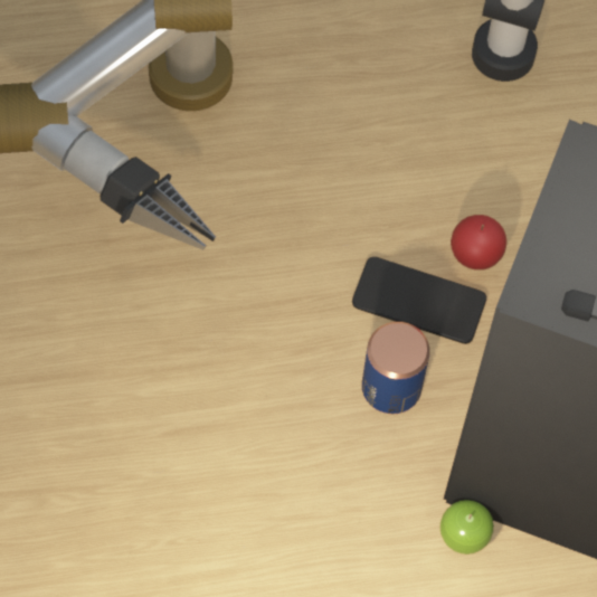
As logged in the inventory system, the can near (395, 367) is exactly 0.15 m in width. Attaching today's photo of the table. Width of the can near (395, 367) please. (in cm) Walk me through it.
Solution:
True size ~ 15.0 cm (as stated)
There's nothing to calculate: the width is 15.0 cm.
